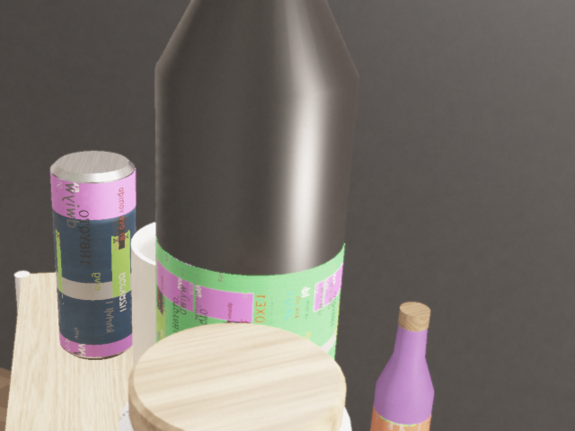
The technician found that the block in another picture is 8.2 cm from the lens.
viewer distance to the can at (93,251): 53.1 cm.
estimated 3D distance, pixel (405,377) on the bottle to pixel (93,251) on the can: 41.2 cm.
